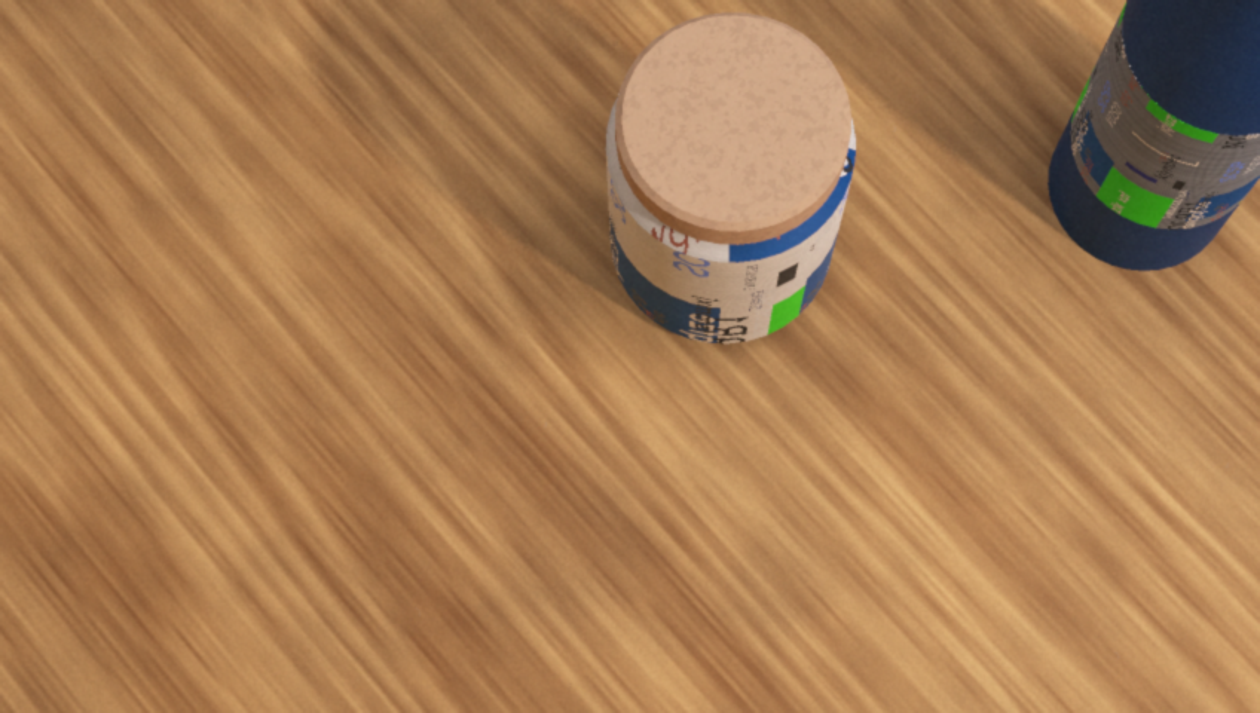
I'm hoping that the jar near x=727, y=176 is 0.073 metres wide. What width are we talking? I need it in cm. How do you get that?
Distance from the camera ≈ 61.1 cm
Edge pixels: (608, 177), (850, 177)
Apparent size = 850 − 608 = 242 px
Focal length ≈ 2120 px
Real size = distance from the camera × apparent size / focal length = 61.1 × 242 / 2120 = 7.0 cm
